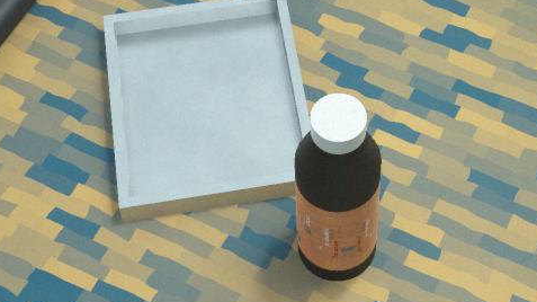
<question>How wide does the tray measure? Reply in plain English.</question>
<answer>Something like 4.9 inches.</answer>
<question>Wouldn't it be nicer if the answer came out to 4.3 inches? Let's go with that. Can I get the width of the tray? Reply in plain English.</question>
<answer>The tray: about 4.9 inches.</answer>
